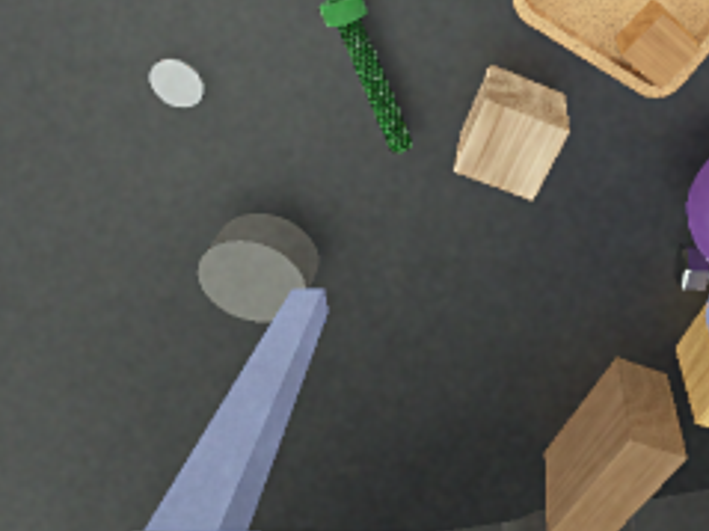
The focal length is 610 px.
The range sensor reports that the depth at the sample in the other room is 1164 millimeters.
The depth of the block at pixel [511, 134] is 208 millimeters.
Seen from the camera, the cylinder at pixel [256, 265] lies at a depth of 293 millimeters.
